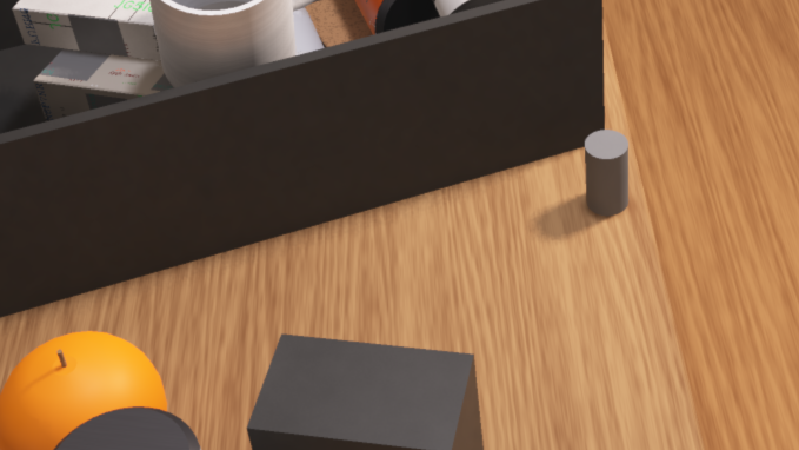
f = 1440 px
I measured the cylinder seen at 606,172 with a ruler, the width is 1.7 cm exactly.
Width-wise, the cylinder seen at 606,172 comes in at 1.7 cm.
